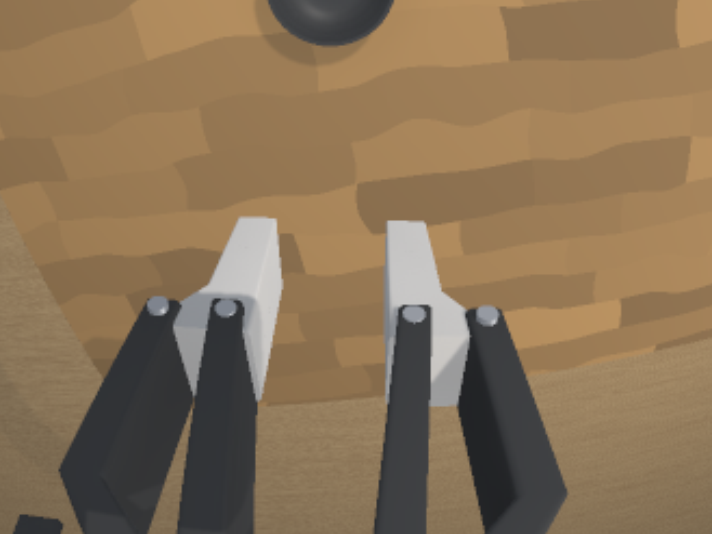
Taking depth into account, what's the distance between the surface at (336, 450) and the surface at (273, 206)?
Approximately 175cm
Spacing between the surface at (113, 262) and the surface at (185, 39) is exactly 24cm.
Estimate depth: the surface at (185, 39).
Approximately 40.5cm
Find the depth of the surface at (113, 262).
Approximately 54.2cm
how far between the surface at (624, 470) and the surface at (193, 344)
Approximately 243cm
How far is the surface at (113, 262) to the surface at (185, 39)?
24cm
